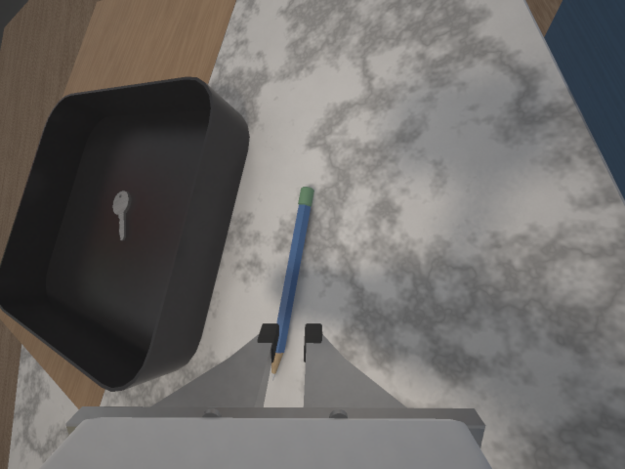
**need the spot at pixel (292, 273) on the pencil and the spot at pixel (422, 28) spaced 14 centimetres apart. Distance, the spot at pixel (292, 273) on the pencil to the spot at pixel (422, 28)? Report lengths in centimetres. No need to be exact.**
19

